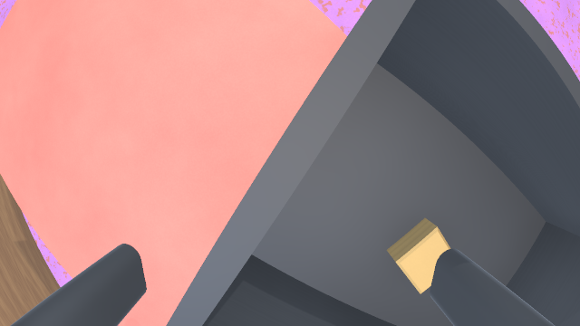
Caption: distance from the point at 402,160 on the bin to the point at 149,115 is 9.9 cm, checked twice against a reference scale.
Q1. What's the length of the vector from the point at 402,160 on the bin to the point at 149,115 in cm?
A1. 9.9 cm

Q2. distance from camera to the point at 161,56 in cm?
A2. 9.5 cm

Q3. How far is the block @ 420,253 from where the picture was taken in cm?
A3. 9.1 cm

